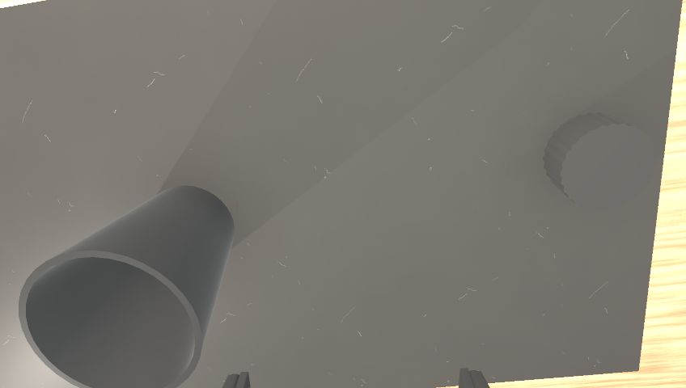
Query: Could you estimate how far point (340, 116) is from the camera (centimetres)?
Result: 25.3 cm
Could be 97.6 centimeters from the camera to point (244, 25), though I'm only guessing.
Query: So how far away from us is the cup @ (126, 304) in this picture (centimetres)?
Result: 24.5 cm
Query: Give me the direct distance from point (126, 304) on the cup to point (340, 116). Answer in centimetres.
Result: 15.2 cm
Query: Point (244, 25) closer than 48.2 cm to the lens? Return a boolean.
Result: True
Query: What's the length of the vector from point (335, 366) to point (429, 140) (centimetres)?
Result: 17.2 cm
